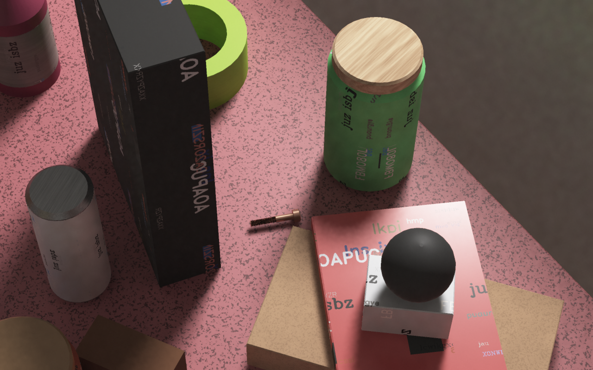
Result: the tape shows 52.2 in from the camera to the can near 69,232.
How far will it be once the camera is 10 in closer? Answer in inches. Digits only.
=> 42.2
